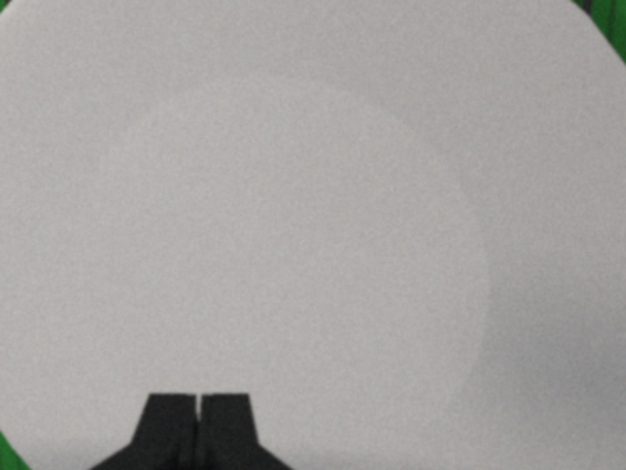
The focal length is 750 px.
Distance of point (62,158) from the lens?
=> It's roughly 262 mm from the lens.
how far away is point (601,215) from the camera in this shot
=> I'd estimate 233 mm.
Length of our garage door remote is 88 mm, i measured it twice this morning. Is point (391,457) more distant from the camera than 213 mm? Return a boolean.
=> True
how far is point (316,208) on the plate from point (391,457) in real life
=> Close to 97 mm.
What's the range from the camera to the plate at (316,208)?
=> Depth: 256 mm.
